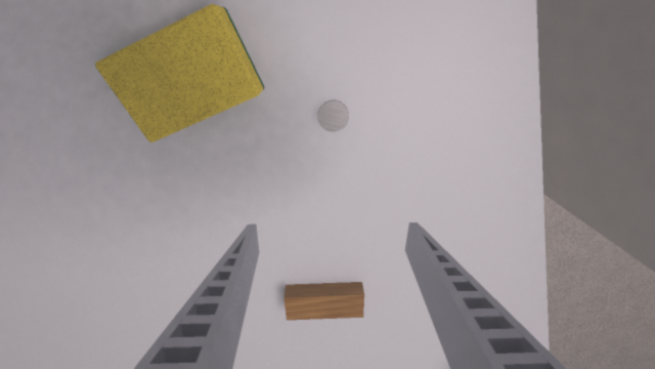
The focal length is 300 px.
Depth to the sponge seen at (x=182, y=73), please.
Roughly 7.7 inches
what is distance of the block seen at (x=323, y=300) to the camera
Roughly 11.8 inches
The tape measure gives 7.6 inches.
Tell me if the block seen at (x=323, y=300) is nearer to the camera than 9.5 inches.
Yes
